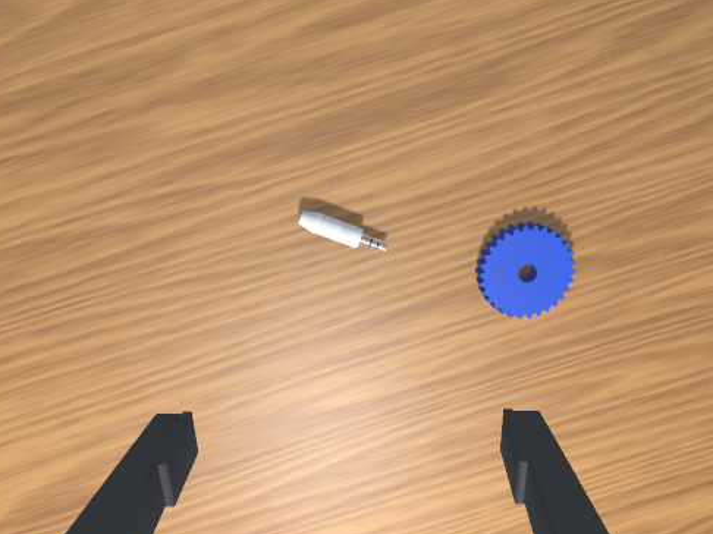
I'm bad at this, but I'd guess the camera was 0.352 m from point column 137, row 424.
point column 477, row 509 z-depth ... 0.341 m
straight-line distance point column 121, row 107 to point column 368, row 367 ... 0.172 m
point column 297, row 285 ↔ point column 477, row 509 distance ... 0.176 m
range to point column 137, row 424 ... 0.312 m
